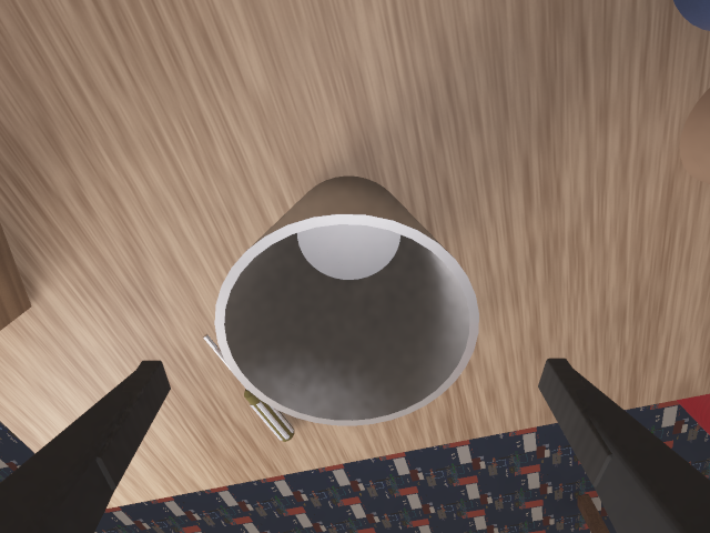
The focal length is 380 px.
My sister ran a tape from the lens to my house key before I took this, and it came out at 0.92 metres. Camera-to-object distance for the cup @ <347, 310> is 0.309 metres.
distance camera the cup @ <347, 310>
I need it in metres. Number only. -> 0.309
